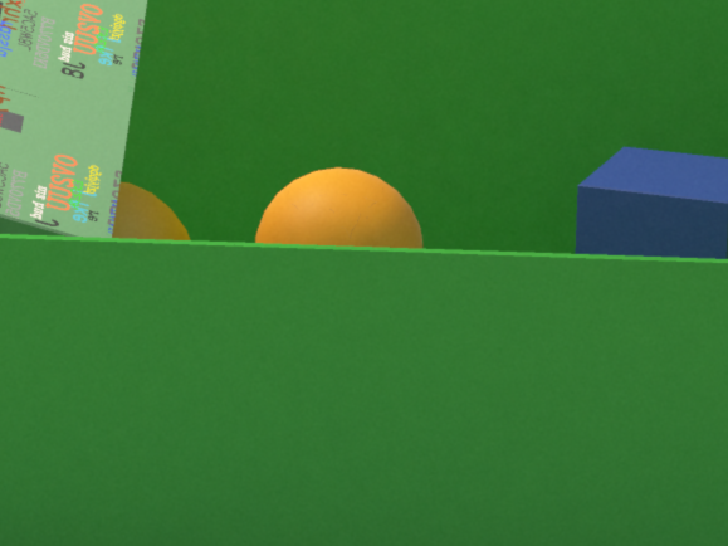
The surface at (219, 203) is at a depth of 2.09m.
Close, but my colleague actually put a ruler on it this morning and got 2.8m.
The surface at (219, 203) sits 2.8m from the camera.
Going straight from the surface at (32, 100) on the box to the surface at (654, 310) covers 0.37m.
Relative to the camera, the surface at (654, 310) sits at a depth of 2.25m.
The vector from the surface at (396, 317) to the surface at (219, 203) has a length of 0.55m.
